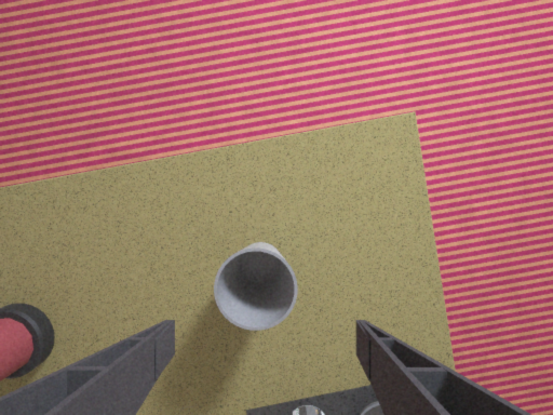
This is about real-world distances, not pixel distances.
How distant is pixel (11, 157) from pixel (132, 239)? 136.1 cm.
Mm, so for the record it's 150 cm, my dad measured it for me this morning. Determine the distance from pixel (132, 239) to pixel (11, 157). 150 cm.
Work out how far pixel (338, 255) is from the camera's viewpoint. 43 cm.
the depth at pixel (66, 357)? 43.5 cm.
